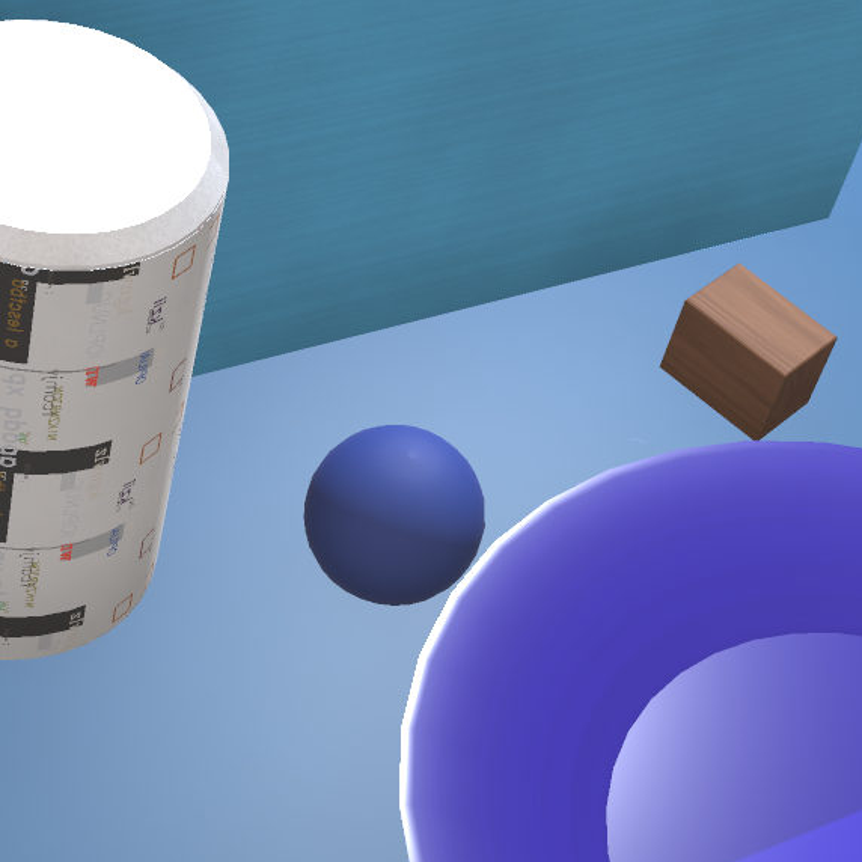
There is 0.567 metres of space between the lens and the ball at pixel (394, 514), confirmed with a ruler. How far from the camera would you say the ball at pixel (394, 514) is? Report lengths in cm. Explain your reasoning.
Distance ≈ 56.7 cm (your figure)
Answer: 56.7 cm
